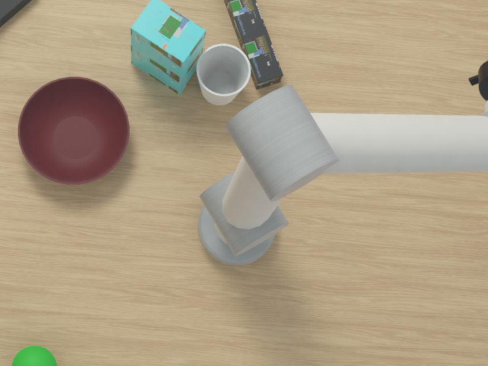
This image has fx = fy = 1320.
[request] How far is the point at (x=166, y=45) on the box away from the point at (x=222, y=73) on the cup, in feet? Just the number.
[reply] 0.7
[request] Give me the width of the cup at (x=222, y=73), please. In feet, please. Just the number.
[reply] 0.3
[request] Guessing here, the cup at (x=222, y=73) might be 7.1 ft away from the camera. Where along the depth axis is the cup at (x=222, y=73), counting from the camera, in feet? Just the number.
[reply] 6.8
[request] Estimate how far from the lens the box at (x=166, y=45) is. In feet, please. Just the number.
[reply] 6.2
